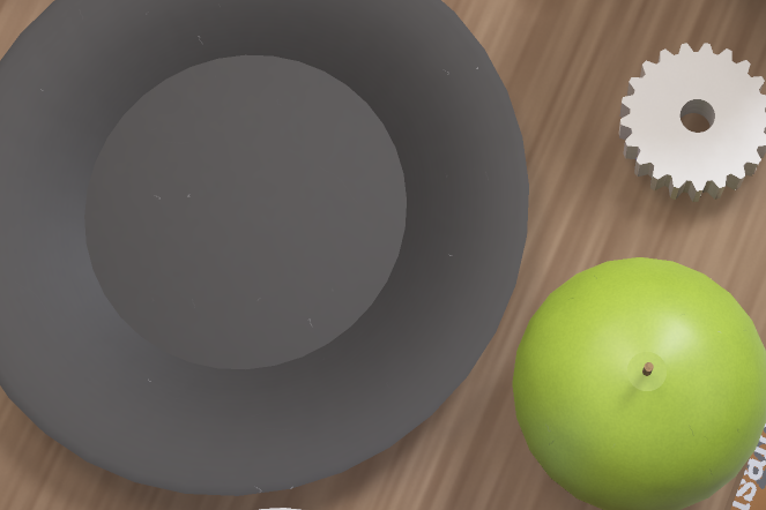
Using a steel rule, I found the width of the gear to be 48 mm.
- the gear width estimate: 48 mm.
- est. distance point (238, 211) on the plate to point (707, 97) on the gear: 156 mm.
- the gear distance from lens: 492 mm.
